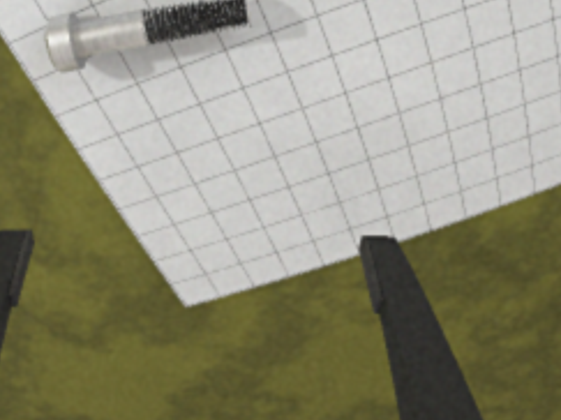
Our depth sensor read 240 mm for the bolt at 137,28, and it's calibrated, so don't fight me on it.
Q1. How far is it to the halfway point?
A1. Going by the figure you gave, it's 120 mm.

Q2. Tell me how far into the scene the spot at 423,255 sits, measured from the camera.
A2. Depth: 372 mm.

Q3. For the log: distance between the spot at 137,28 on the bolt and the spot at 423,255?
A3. I get 212 mm.

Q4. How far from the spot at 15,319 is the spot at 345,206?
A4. I get 210 mm.

